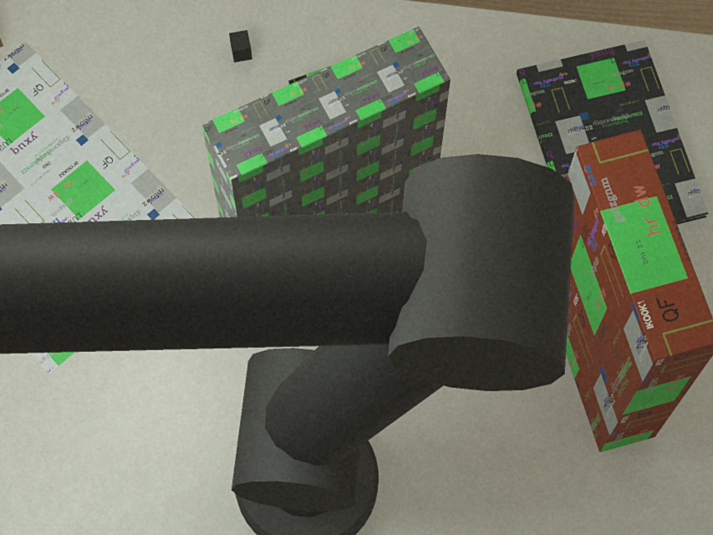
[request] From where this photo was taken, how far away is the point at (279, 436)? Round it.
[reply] 1.25 m
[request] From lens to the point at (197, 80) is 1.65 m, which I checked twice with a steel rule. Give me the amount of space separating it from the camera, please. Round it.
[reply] 1.65 m
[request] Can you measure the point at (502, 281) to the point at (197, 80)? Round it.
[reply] 0.82 m
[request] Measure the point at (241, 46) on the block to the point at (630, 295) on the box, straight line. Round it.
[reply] 0.56 m
